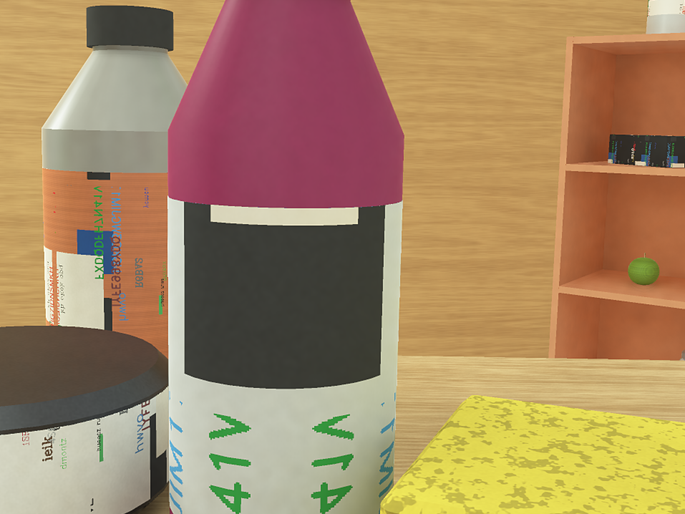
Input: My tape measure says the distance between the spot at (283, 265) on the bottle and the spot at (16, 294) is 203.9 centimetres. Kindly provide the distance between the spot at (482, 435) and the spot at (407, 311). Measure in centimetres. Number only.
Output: 207.9
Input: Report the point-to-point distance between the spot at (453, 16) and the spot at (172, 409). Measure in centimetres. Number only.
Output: 208.7
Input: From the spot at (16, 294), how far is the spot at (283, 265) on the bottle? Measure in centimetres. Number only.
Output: 203.9
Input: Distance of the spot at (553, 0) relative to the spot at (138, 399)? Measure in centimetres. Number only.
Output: 217.8
